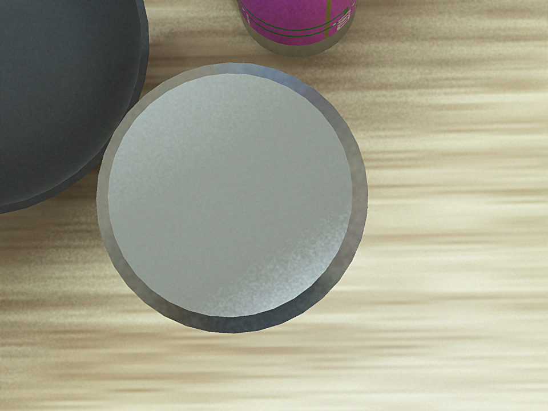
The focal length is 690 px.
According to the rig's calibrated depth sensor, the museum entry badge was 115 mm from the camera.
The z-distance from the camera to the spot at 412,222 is 281 mm.
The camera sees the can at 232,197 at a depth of 162 mm.
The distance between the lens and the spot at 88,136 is 279 mm.
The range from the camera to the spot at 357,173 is 163 mm.
